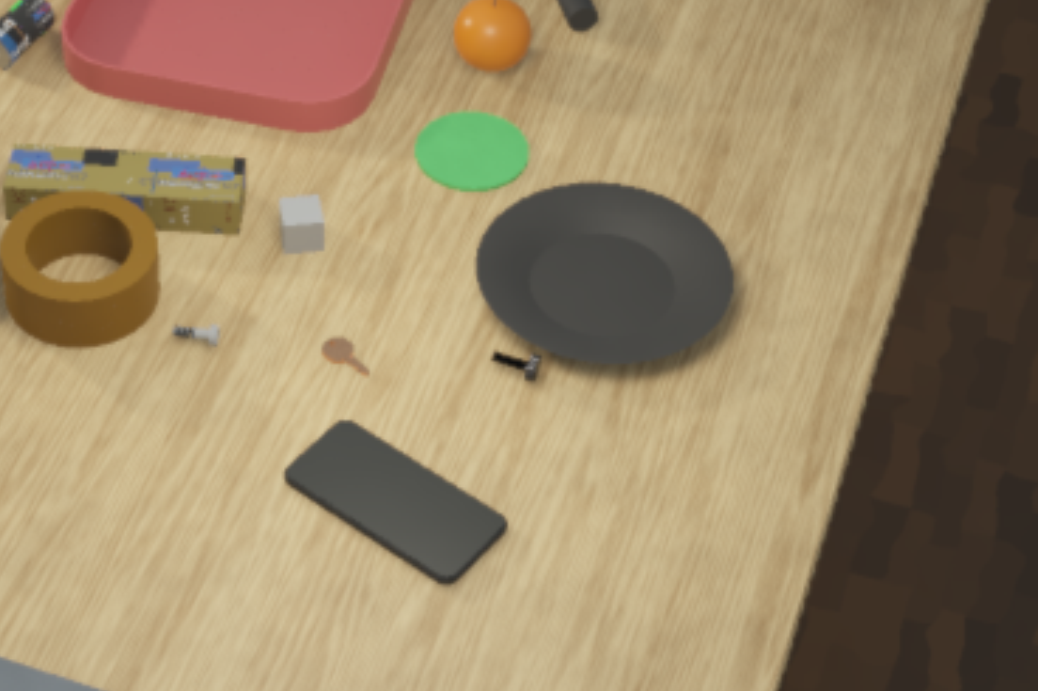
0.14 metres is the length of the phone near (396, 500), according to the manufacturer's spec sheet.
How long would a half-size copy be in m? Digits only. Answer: 0.07
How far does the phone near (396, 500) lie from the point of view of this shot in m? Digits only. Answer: 1.67
